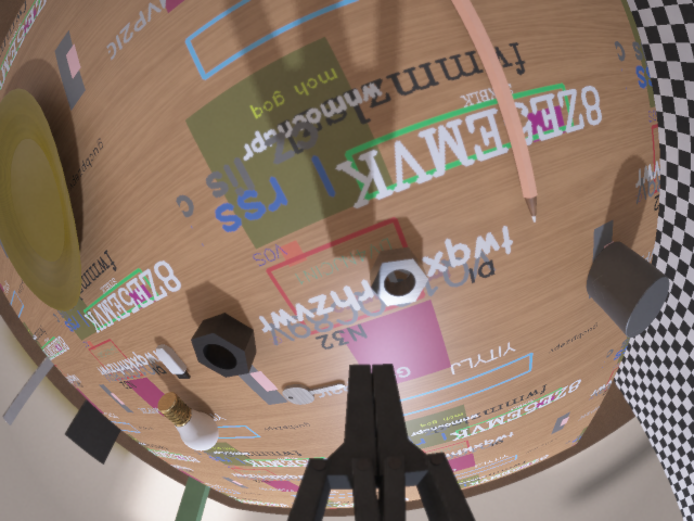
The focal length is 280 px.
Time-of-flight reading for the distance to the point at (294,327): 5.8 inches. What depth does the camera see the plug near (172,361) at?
6.3 inches.

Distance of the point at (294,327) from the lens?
5.8 inches.

